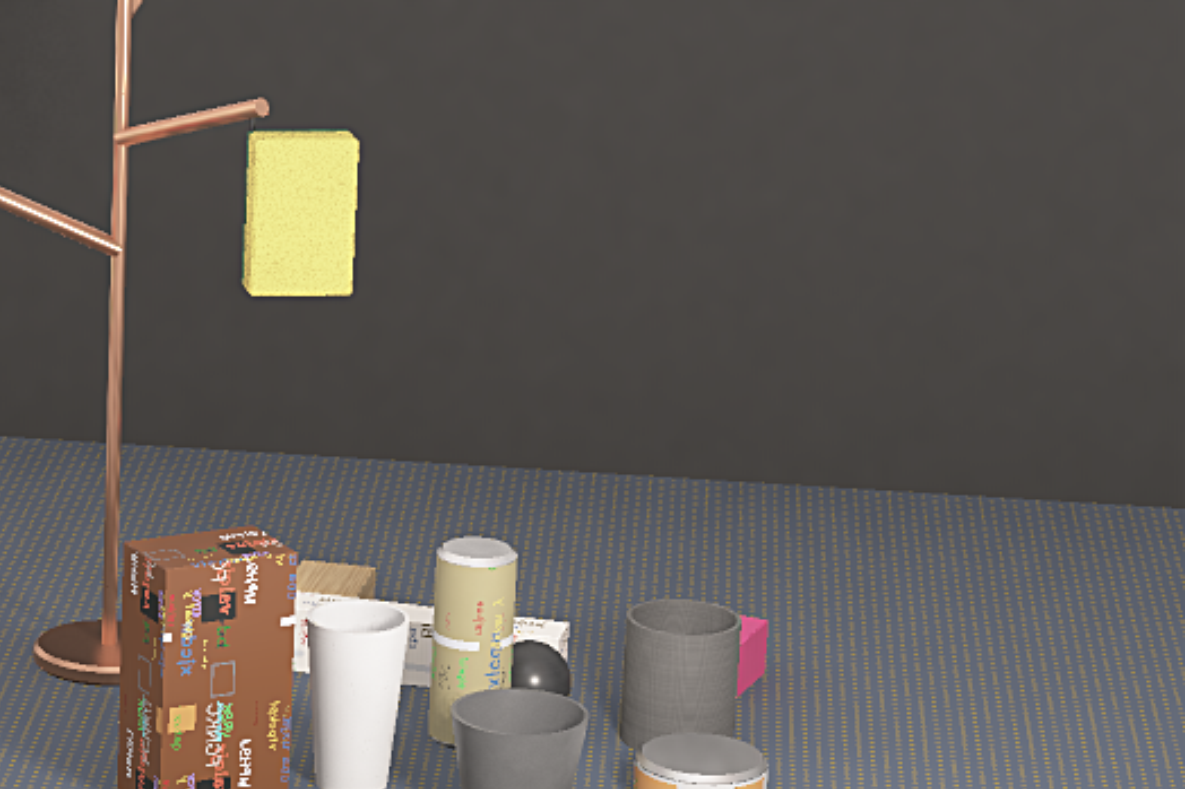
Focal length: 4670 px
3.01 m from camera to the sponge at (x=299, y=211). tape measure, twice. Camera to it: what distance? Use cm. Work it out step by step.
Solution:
Distance from the camera ≈ 301.0 cm (your figure)
There's nothing to calculate: the depth is 301.0 cm.
